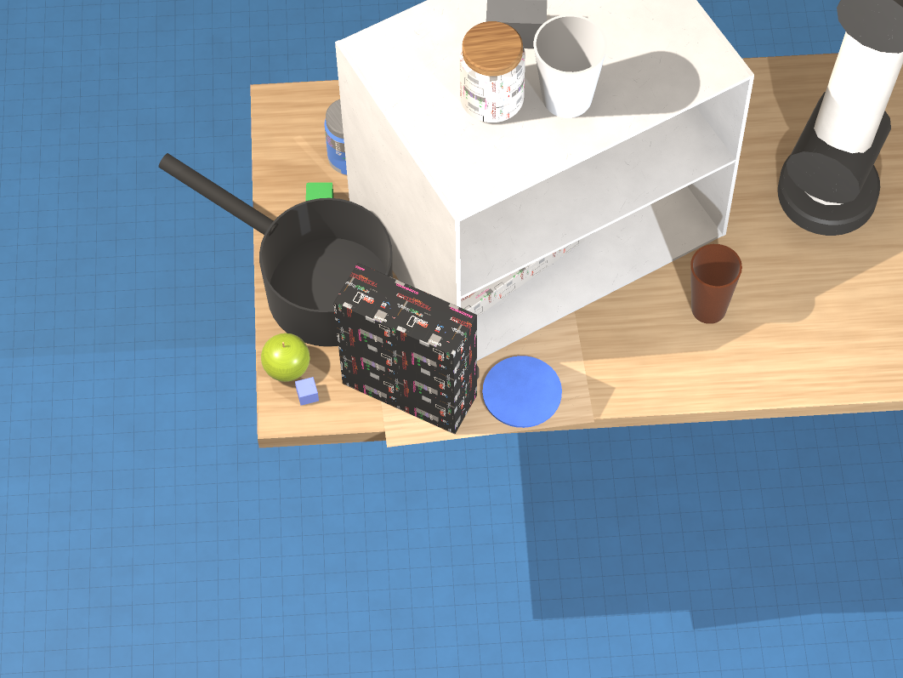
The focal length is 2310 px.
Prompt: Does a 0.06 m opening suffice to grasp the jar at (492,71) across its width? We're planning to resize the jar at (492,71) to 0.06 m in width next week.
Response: no

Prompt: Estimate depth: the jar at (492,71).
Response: ~2.63 m

